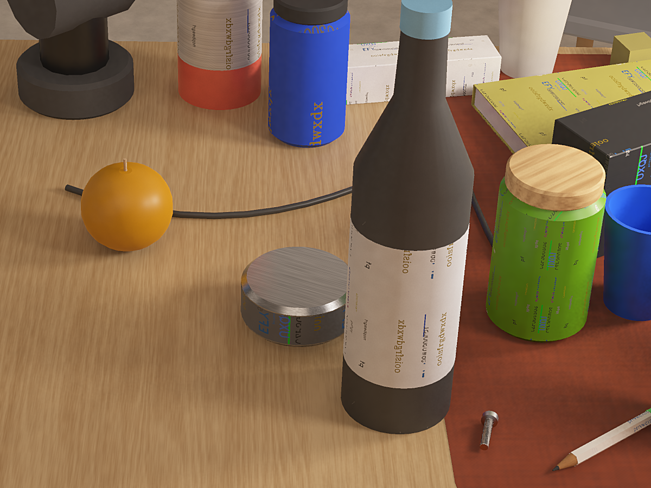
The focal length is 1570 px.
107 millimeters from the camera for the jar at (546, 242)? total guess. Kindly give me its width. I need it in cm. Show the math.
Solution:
Depth ≈ 111.8 cm
Opposite edges: (494, 235), (597, 251)
Size in the image = √((597 − 494)² + (251 − 235)²) = 104 px
Real size = depth × size in the image / focal length = 111.8 × 104 / 1570 = 7.4 cm
